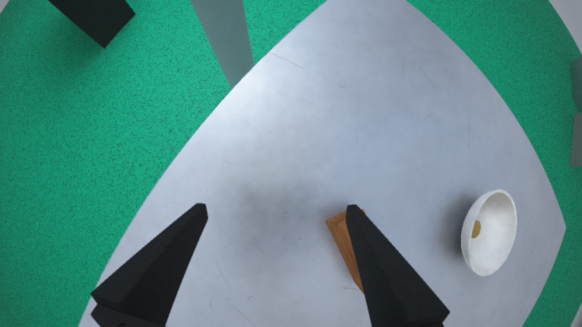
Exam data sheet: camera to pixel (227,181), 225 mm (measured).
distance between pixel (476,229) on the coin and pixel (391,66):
237 mm.
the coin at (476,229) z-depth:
229 mm.
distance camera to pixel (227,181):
225 mm.
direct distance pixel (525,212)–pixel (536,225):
64 mm.
